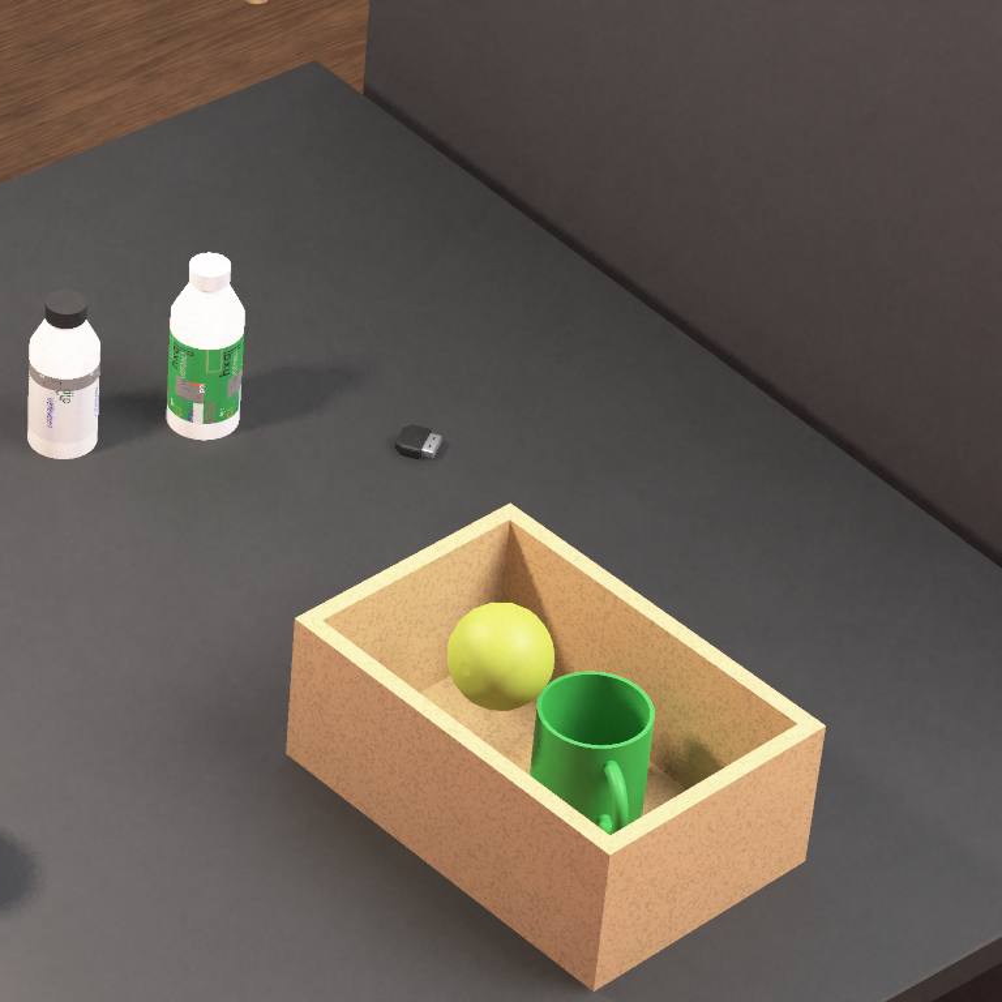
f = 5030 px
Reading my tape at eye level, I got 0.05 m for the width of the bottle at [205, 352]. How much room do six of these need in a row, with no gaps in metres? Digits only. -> 0.3
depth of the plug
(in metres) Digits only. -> 3.54
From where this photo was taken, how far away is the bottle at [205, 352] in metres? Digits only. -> 3.5
